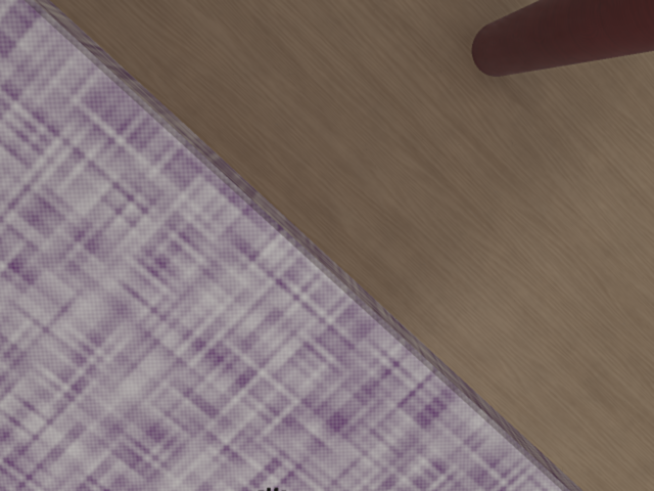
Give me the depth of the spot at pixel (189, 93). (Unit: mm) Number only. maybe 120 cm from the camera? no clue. 1034
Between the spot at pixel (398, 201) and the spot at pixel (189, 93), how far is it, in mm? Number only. 404
